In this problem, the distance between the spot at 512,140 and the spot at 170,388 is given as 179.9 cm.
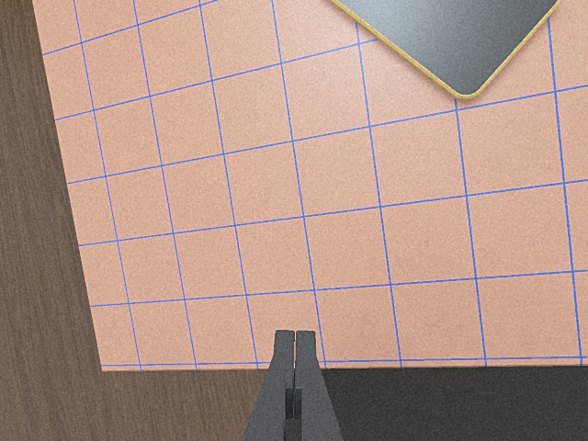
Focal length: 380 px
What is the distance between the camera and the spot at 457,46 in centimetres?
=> 30.2 cm
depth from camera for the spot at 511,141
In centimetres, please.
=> 30.9 cm
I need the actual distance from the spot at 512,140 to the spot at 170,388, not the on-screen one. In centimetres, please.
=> 179.9 cm
